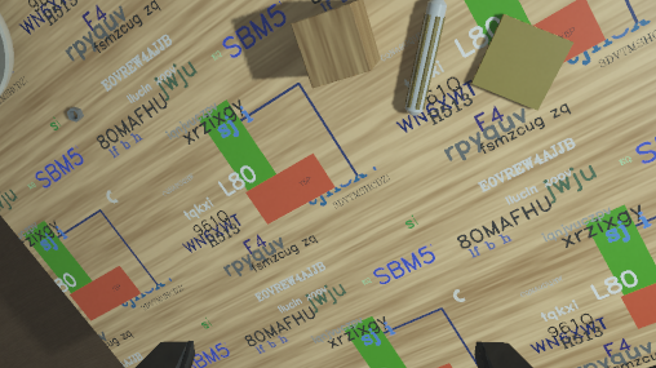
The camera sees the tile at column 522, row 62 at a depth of 361 mm.
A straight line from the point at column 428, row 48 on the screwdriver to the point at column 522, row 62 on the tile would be 60 mm long.
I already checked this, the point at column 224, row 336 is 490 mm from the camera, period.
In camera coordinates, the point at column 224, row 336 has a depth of 490 mm.
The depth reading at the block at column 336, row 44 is 337 mm.
